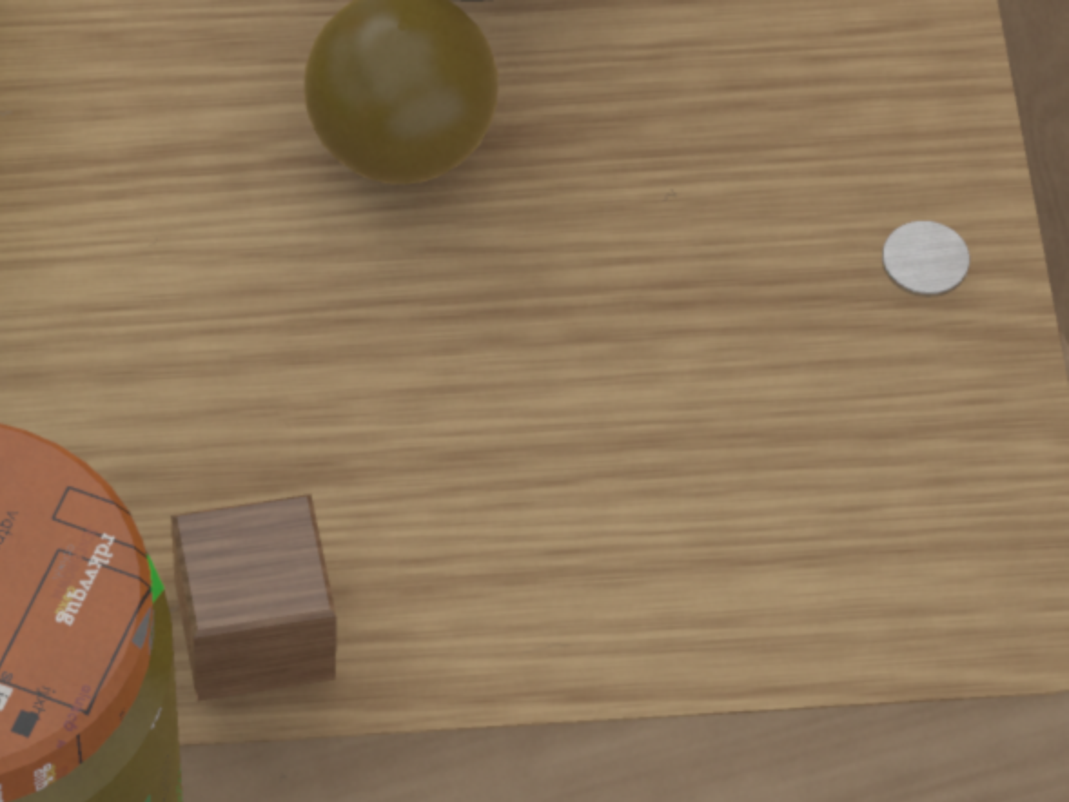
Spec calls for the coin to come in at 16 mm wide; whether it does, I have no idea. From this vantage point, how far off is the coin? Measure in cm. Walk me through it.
Physical span ~ 1.9 cm
Edges: (882, 259), (968, 259)
Span in pixels = 968 - 882 = 86 px
Focal length ~ 4280 px
Depth = focal length * physical span / span in pixels = 4280 * 1.9 / 86 = 94.6 cm
